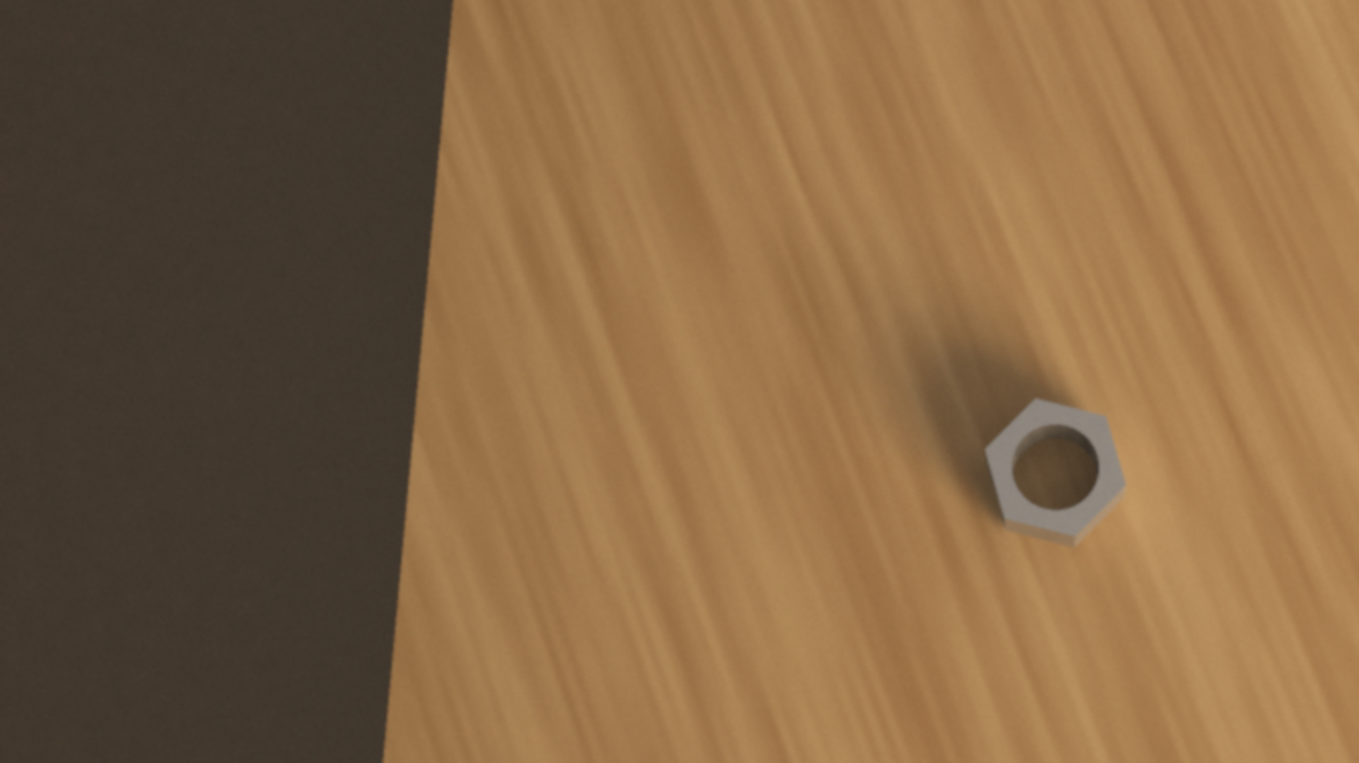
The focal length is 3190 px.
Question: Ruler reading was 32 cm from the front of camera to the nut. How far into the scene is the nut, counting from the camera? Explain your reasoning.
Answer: Distance ≈ 32.0 cm (given)
There's nothing to calculate: the depth is 32.0 cm.
